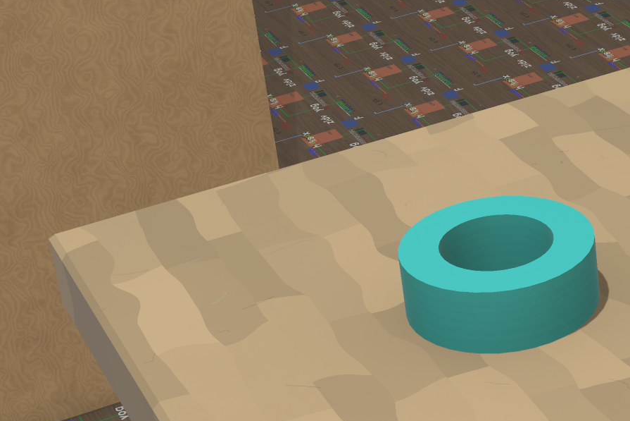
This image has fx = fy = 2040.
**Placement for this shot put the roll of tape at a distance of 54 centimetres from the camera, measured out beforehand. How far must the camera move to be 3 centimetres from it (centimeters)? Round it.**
51 centimetres.

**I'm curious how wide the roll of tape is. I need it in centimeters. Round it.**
5 centimetres.

